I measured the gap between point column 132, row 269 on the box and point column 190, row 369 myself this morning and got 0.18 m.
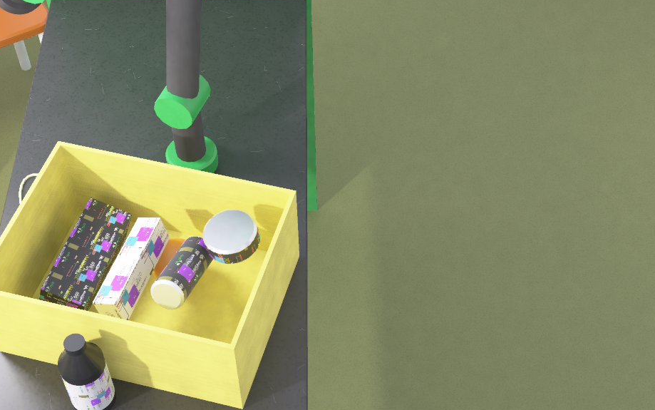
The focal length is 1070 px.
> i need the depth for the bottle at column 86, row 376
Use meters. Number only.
1.52
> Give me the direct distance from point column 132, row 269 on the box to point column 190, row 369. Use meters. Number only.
0.18
